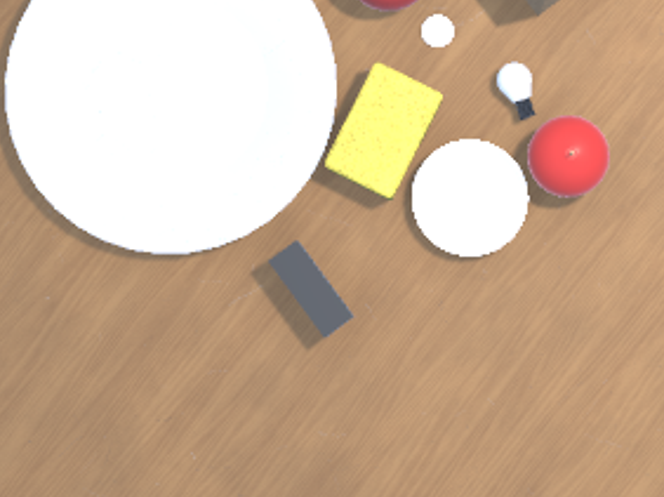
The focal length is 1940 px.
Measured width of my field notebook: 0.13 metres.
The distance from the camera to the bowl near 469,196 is 1.46 metres.
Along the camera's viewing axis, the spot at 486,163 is 1.46 metres out.
